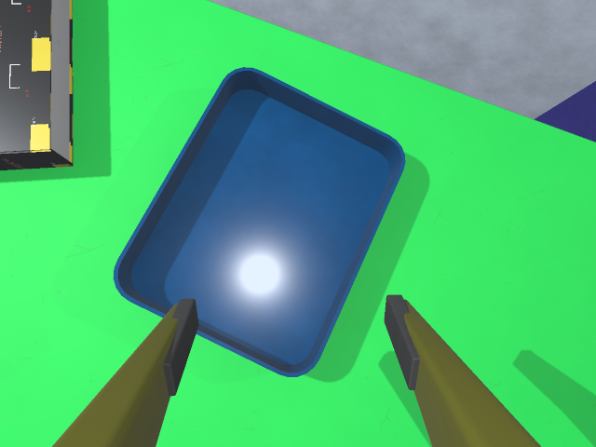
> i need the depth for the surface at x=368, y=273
0.285 m
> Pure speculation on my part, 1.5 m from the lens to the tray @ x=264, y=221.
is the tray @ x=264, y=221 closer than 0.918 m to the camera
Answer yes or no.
yes
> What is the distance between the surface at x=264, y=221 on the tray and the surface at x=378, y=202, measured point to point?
0.086 m
